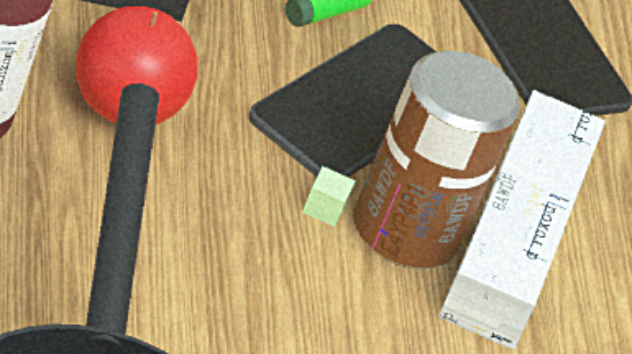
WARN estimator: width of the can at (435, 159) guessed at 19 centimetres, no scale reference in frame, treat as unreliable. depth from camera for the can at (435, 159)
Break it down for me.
Actual span ≈ 6.5 cm
Edges: (383, 137), (487, 181)
Span in pixels = √((487 - 383)² + (181 - 137)²) = 113 px
Focal length ≈ 3910 px
Depth = focal length · actual span / span in pixels = 3910 · 6.5 / 113 = 224.9 cm
